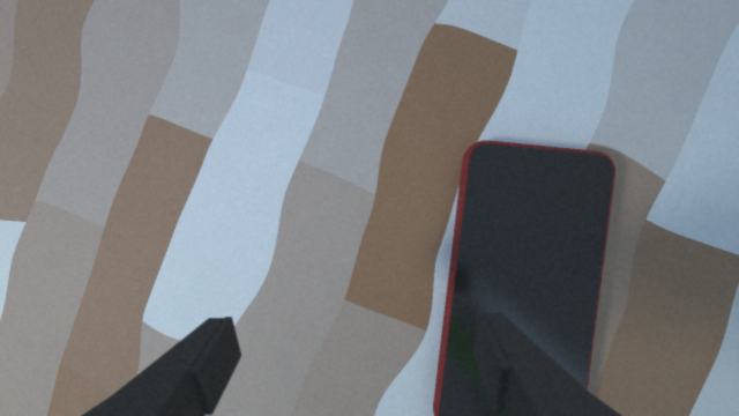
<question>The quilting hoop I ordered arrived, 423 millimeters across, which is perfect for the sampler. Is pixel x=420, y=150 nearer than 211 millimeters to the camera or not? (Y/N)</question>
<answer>Y</answer>
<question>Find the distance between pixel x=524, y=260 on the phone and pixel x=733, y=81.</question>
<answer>130 millimeters</answer>
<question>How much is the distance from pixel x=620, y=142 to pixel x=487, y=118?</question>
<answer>64 millimeters</answer>
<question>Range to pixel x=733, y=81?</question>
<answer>150 millimeters</answer>
